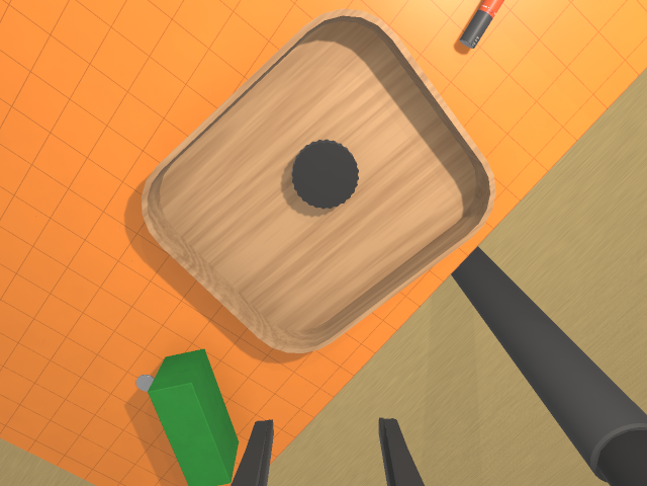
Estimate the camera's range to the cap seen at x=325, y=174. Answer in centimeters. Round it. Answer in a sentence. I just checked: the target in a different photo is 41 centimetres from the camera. The cap seen at x=325, y=174 sits 39 centimetres from the camera.
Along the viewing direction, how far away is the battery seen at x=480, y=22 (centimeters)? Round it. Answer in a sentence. The camera sees the battery seen at x=480, y=22 at a depth of 36 centimetres.
